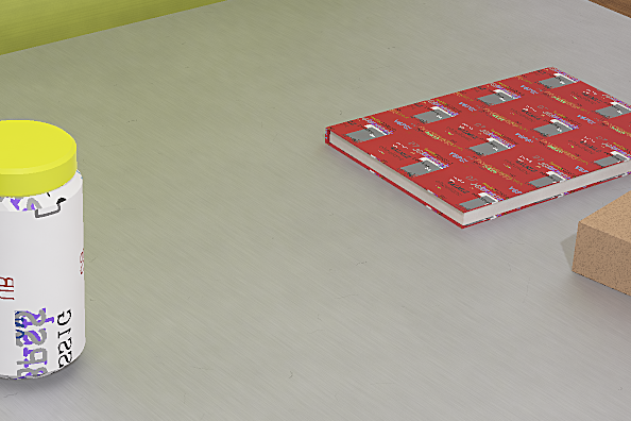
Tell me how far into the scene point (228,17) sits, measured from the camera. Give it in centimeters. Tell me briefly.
129.9 cm.
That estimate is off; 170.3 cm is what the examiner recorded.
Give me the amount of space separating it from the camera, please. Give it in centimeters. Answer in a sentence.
It's 170.3 cm, as stated.
